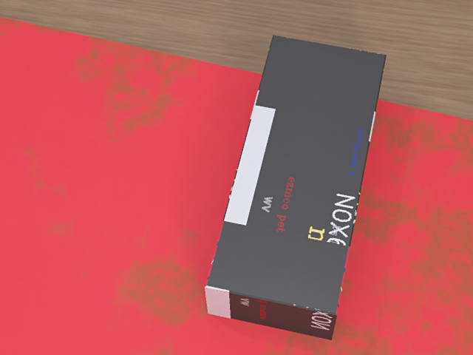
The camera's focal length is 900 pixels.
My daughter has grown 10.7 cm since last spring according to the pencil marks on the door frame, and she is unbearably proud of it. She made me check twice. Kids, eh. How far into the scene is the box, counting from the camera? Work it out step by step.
True span ≈ 16.7 cm
Edges: (266, 325), (320, 44)
Span in pixels = sqrt((320 - 266)^2 + (325 - 44)^2) = 286 px
Depth = focal length * true span / span in pixels = 900 * 16.7 / 286 = 52.6 cm
